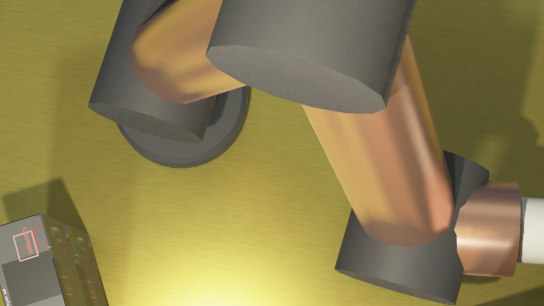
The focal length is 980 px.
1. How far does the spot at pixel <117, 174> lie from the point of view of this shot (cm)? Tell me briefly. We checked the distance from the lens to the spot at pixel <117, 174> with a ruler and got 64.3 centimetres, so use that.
64.3 centimetres.
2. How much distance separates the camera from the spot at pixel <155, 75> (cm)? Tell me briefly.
It's 48.6 centimetres away.
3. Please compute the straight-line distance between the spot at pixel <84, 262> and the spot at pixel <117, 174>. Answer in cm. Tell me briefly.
I get 7.7 centimetres.
